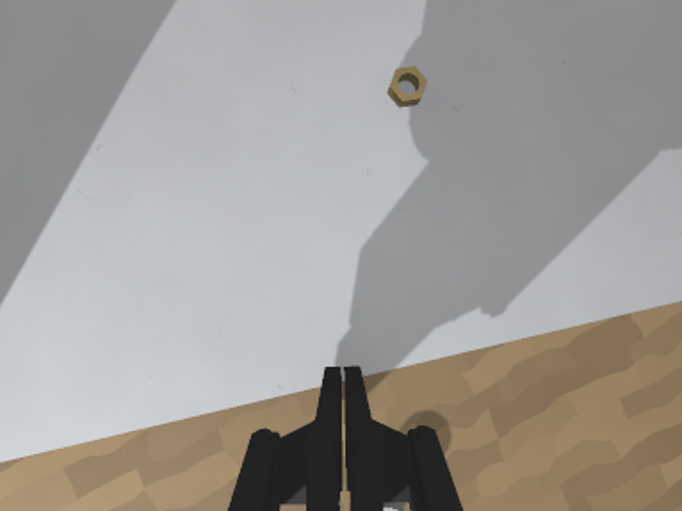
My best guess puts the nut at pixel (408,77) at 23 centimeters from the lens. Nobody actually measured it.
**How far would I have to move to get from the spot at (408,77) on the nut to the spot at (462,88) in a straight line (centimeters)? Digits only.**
2.2

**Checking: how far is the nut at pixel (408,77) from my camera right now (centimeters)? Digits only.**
17.8

